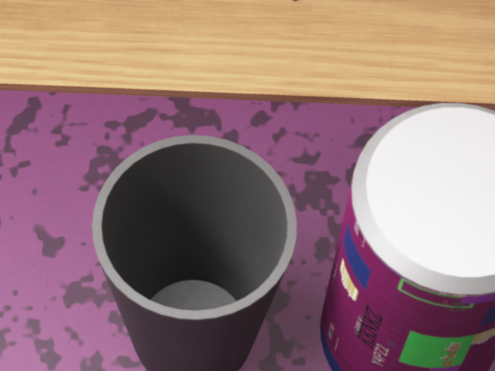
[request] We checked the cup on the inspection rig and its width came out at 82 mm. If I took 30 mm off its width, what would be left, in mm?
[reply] 52
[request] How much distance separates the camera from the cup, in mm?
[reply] 684
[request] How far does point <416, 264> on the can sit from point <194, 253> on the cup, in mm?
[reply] 165
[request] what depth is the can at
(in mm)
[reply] 544
